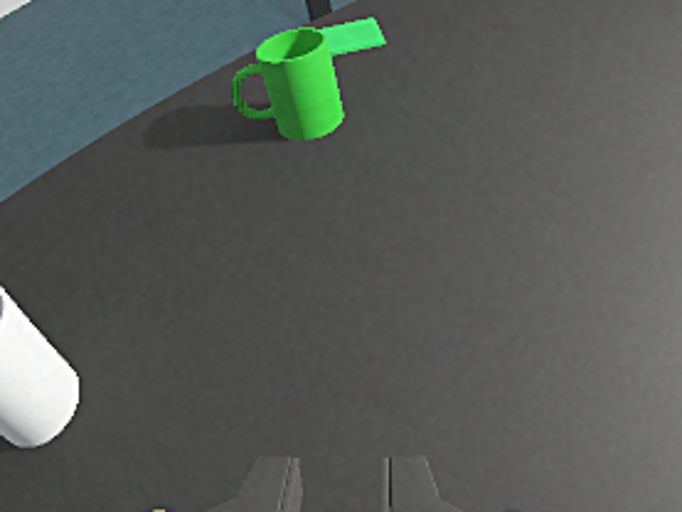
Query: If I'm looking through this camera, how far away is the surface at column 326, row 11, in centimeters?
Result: 223.3 cm
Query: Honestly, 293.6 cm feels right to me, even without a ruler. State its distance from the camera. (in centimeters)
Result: 223.3 cm
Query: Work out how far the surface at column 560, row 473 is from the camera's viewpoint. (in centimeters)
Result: 31.9 cm
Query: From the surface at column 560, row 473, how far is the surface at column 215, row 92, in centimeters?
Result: 59.1 cm
